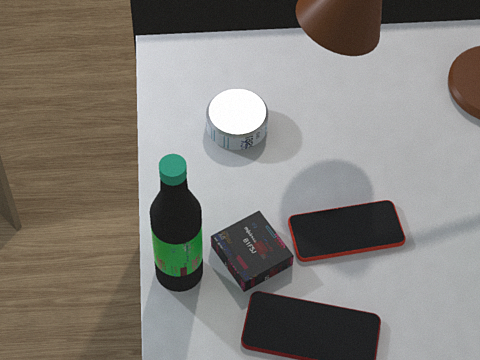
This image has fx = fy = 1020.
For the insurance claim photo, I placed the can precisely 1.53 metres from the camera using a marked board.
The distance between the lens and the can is 1.53 metres.
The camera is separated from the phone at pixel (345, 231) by 1.45 metres.
